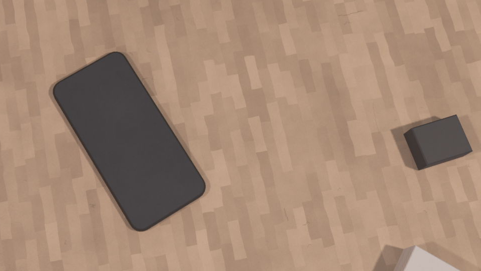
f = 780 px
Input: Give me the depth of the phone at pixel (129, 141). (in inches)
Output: 27.9
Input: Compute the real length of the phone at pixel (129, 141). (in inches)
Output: 6.2
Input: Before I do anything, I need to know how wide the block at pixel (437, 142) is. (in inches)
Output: 1.9
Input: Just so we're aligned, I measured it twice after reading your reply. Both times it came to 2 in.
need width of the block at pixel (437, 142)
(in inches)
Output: 2
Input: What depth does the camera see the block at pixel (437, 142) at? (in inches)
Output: 28.4
